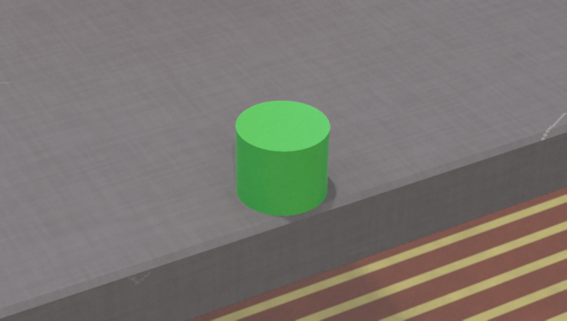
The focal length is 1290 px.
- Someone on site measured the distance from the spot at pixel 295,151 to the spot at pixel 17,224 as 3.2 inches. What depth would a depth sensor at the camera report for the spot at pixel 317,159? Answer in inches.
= 14.4
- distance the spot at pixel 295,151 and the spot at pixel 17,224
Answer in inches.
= 3.2
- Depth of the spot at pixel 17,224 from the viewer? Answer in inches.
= 14.4
